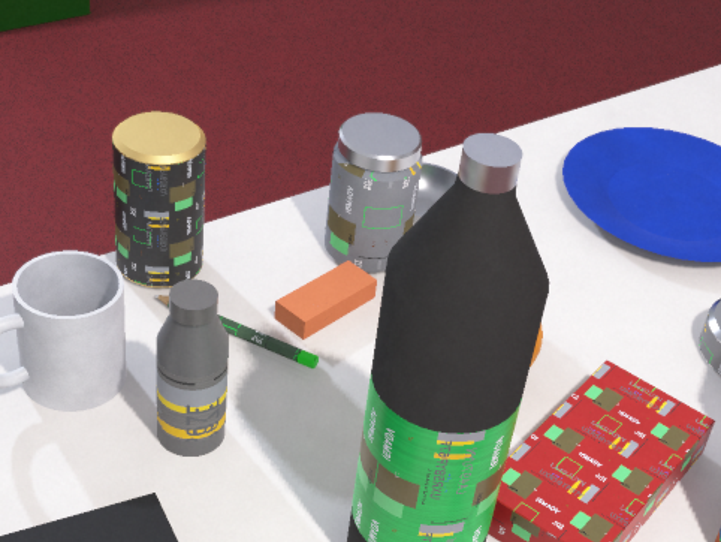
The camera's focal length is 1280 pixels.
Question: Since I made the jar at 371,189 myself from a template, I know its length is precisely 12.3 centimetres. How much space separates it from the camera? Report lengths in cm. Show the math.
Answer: Physical size: about 12.3 cm (as stated)
Opposite edges: (362, 268), (384, 114)
Apparent size = sqrt((384 - 362)^2 + (268 - 114)^2) = 156 px
Distance from the camera = focal length * physical size / apparent size = 1280 * 12.3 / 156 = 100.9 cm
